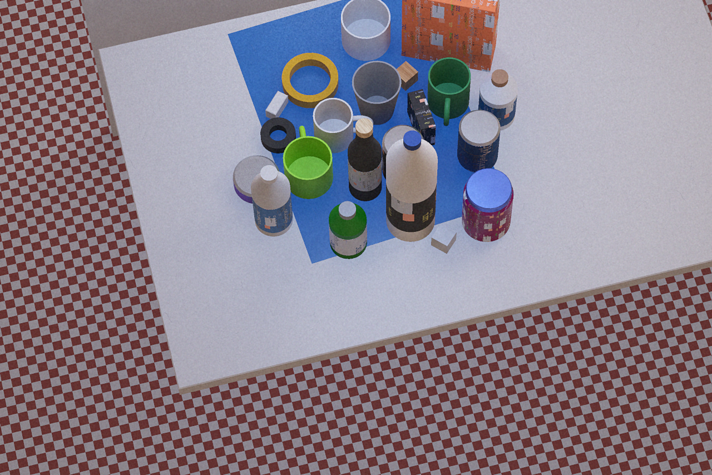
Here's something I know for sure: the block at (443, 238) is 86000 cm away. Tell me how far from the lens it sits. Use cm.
About 392 cm, going by the photo. Is 86000 cm a typo?
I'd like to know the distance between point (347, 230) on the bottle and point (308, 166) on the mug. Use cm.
22 cm or so.
